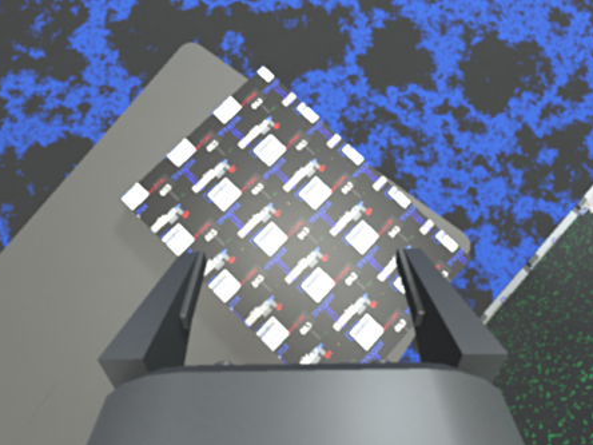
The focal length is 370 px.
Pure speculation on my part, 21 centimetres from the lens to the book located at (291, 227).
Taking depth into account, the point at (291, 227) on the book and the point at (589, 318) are 74 centimetres apart.
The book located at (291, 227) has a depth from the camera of 31 centimetres.
